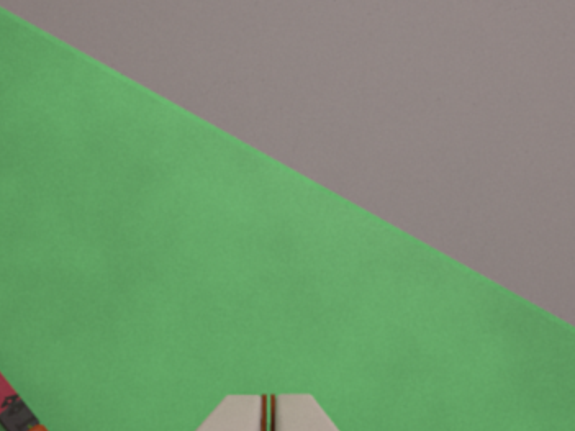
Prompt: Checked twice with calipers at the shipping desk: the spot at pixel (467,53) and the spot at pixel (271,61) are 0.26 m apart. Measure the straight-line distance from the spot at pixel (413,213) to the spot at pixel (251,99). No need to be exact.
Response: I get 0.26 m.

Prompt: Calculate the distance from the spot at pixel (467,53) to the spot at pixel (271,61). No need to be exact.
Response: That's given as 0.26 m.

